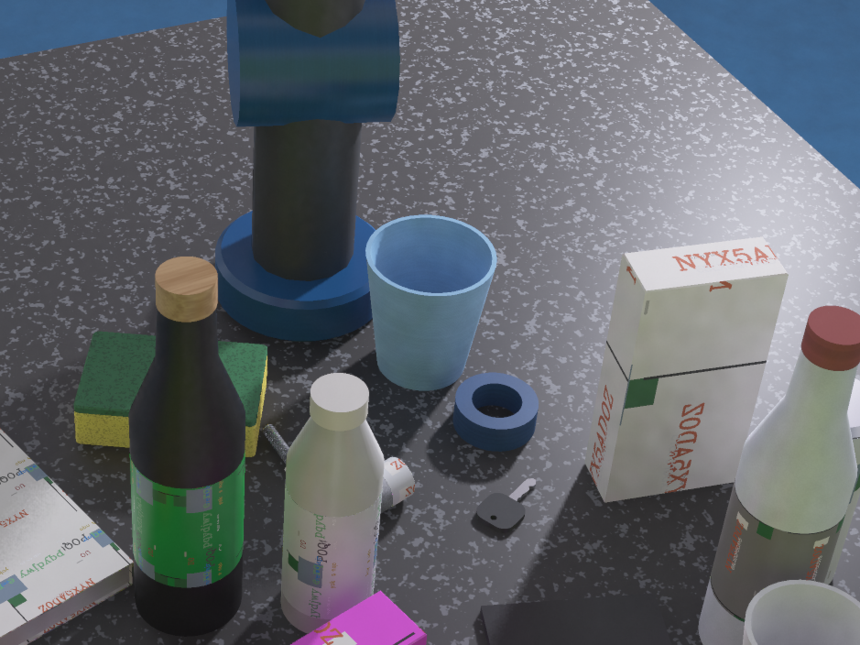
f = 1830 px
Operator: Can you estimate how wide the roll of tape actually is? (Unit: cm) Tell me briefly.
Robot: 5.1 cm wide.
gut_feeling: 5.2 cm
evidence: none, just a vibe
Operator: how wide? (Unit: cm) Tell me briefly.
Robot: 5.1 cm, roughly.
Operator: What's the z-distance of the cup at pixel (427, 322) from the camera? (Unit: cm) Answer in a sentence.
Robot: The cup at pixel (427, 322) sits about 113.4 cm away.
